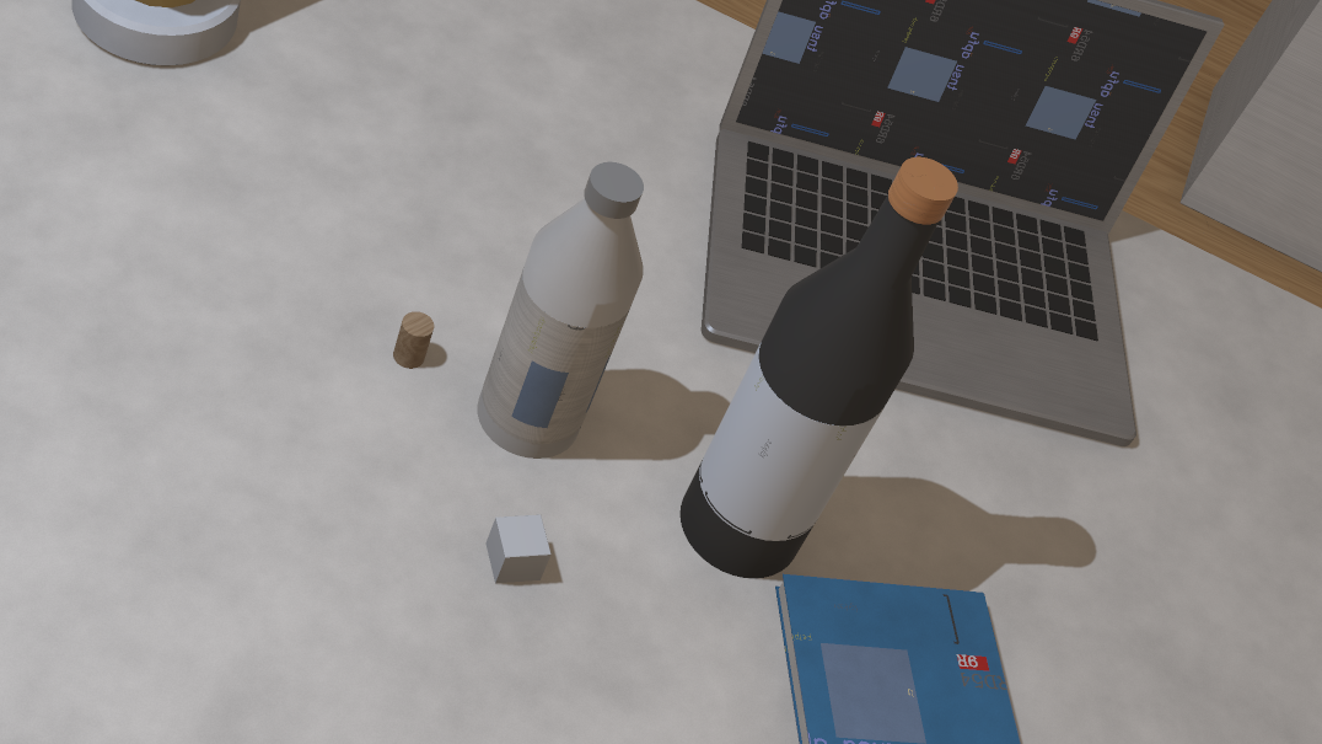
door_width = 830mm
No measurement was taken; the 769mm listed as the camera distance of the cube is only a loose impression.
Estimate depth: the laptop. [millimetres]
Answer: 1316mm
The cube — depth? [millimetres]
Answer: 1026mm
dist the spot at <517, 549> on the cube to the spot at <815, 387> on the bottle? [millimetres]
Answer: 195mm
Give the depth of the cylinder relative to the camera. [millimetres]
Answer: 1110mm
